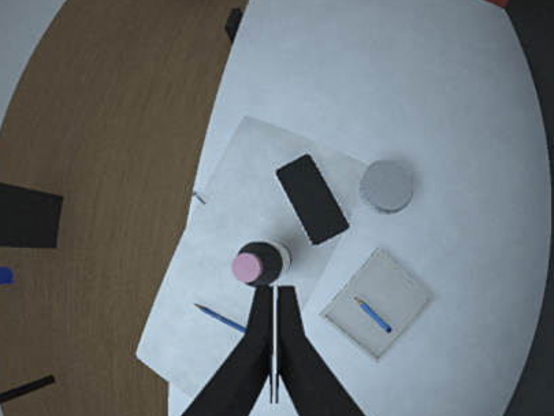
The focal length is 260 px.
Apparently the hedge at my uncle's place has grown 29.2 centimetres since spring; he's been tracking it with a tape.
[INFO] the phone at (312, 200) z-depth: 41.3 centimetres.
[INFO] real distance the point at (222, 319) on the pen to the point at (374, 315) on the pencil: 25.2 centimetres.
